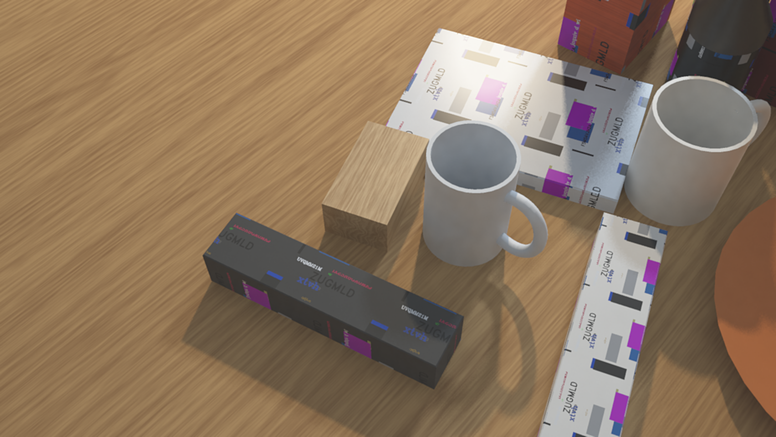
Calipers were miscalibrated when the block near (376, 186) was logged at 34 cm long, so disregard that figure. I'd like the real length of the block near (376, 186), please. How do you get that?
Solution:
Distance ≈ 64.8 cm
Endpoints: (349, 238), (401, 130)
Size in pixels = √((401 − 349)² + (238 − 130)²) = 120 px
Focal length ≈ 810 px
Physical size = distance × size in pixels ÷ focal length = 64.8 × 120 ÷ 810 = 9.6 cm
